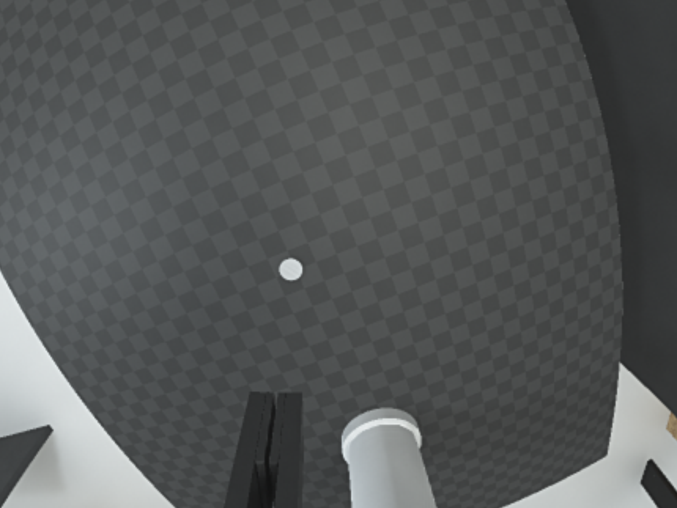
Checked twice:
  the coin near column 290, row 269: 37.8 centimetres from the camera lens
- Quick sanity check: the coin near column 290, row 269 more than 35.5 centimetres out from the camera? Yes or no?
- Yes
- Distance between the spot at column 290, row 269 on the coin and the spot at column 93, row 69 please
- 29.3 centimetres
